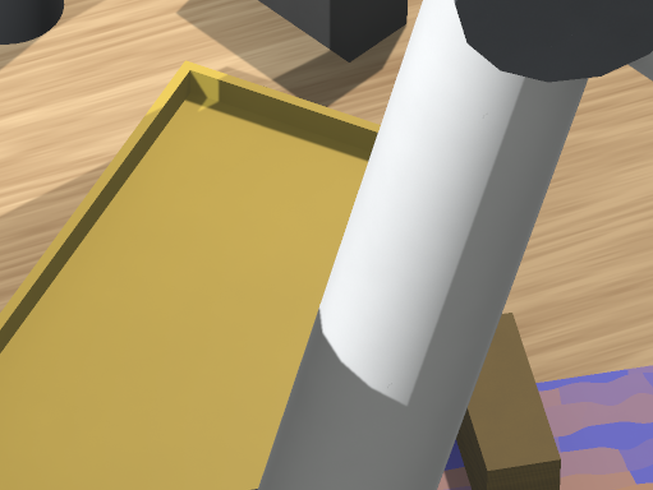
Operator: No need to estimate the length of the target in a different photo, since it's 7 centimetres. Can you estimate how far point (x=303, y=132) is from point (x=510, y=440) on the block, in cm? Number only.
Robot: 28
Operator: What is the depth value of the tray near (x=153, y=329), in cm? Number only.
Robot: 282
